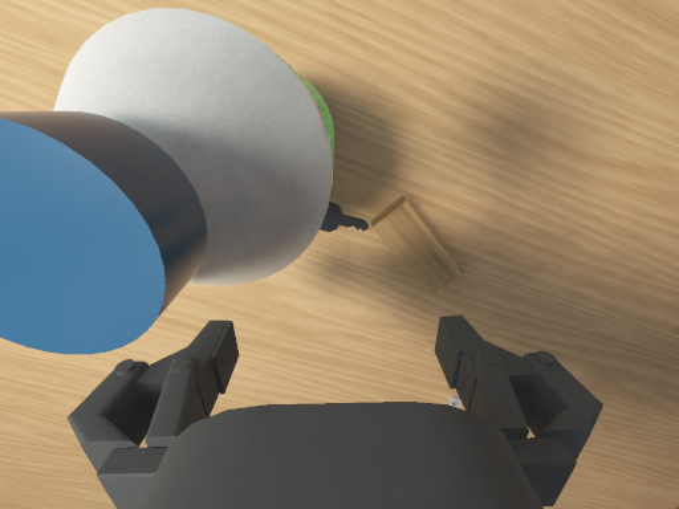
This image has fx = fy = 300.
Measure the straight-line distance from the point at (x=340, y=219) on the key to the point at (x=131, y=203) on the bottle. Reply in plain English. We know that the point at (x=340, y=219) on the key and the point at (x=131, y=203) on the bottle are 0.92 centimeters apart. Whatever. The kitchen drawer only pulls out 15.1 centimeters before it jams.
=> About 16.6 centimeters, going by the photo. Is 0.92 centimeters a typo?
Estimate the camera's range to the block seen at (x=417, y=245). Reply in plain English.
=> Looks like 19.2 centimeters.
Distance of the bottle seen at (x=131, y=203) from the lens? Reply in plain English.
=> 3.2 centimeters.
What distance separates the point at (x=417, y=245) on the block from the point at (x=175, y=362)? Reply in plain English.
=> Just about 14.9 centimeters.
